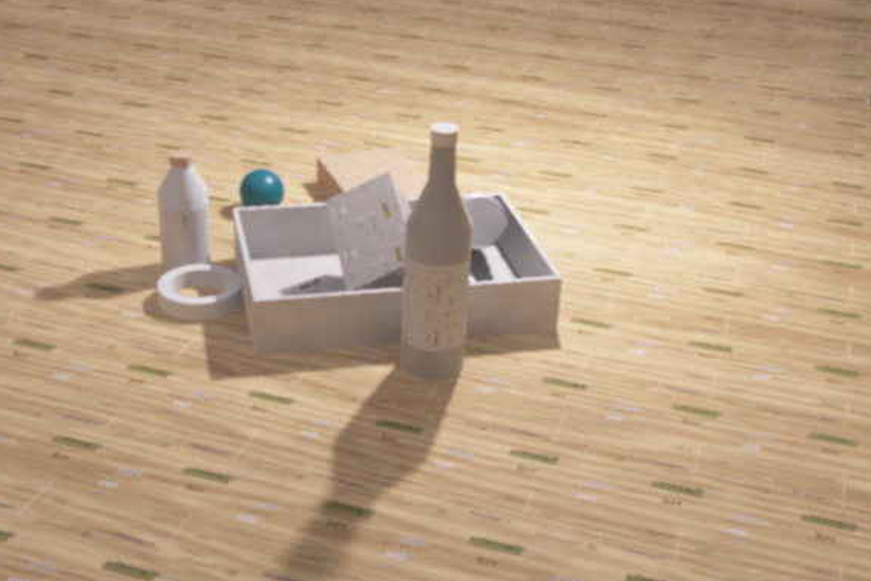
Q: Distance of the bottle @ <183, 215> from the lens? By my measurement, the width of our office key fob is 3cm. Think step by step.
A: True span ≈ 6.2 cm
Opposite edges: (158, 212), (207, 210)
Span in pixels = √((207 - 158)² + (212 - 210)²) = 49 px
Focal length ≈ 1240 px
Distance = focal length × true span / span in pixels = 1240 × 6.2 / 49 = 156.9 cm
